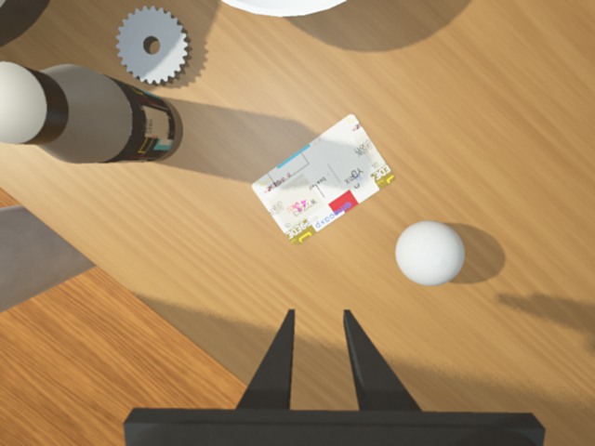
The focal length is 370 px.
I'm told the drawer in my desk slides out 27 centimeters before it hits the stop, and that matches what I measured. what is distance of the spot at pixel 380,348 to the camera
about 28.2 centimeters
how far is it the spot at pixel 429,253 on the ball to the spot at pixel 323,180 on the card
about 8.6 centimeters
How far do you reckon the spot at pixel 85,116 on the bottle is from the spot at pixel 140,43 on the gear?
about 10.8 centimeters
